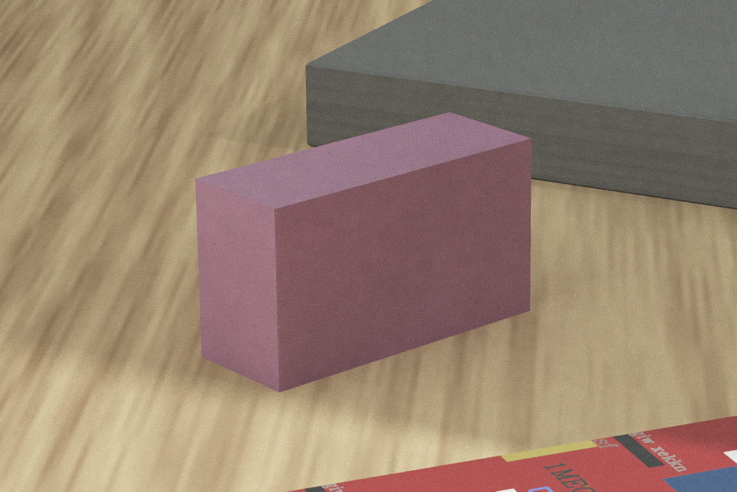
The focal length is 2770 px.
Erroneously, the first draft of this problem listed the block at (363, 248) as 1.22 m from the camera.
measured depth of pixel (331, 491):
0.61 m
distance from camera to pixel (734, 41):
0.89 m
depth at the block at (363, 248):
0.69 m
